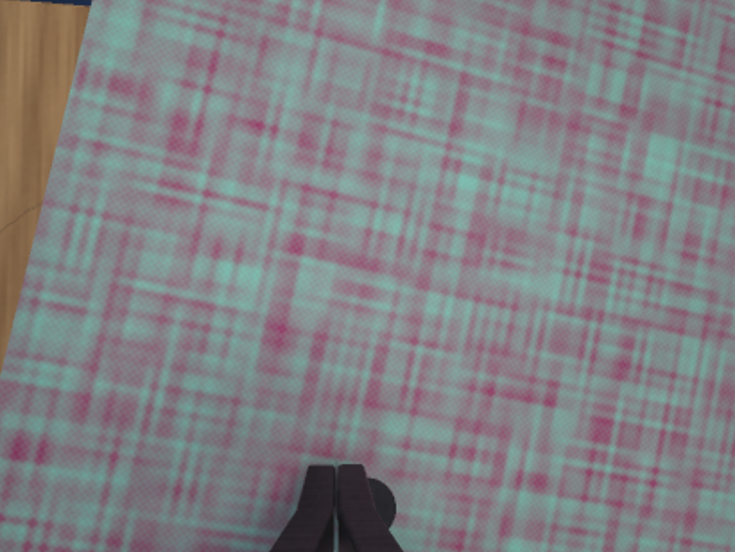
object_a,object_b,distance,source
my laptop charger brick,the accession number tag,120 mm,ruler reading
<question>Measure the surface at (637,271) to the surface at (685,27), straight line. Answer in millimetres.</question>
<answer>104</answer>
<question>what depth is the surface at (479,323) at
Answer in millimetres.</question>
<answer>171</answer>
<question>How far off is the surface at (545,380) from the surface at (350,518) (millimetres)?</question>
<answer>95</answer>
